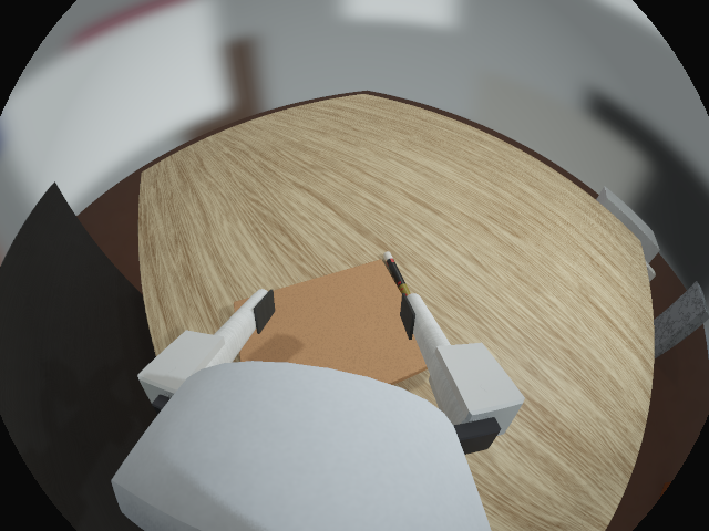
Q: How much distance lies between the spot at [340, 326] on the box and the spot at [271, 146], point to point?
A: Straight line: 21 inches.
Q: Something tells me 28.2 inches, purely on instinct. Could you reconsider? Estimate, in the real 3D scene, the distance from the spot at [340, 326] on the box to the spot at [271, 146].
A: Straight line: 21 inches.
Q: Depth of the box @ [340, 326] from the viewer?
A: Maybe 8.7 inches.
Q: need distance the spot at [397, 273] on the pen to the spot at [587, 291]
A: It comes to 13.7 inches.
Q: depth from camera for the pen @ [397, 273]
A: I'd say 11 inches.
